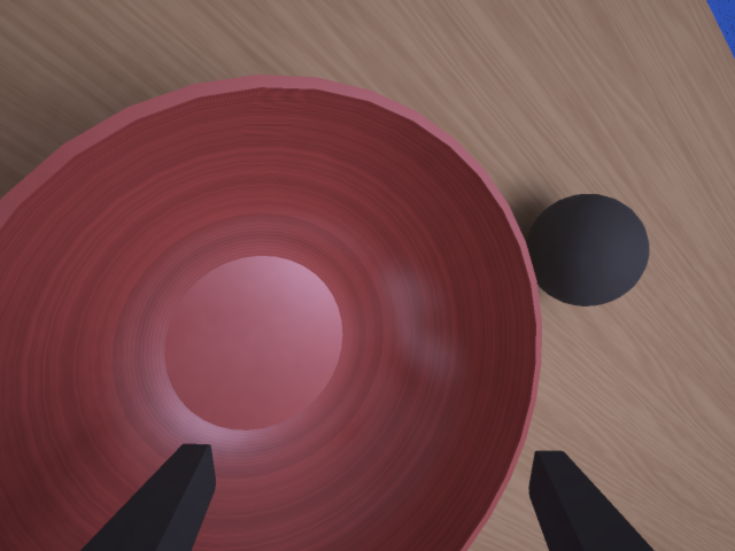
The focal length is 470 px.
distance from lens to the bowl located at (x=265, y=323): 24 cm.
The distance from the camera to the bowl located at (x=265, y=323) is 24 cm.
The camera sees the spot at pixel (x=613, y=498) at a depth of 41 cm.
